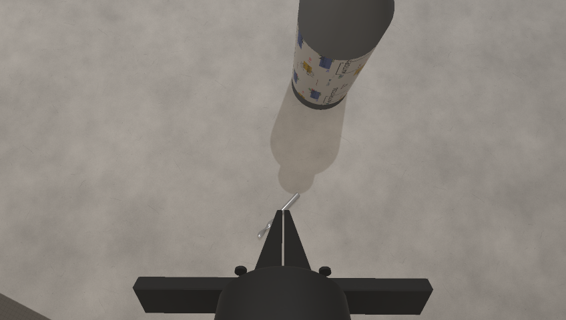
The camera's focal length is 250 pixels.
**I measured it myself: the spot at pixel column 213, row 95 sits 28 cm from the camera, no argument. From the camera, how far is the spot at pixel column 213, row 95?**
28 cm

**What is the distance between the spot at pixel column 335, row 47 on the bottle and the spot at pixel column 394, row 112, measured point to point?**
14.6 cm

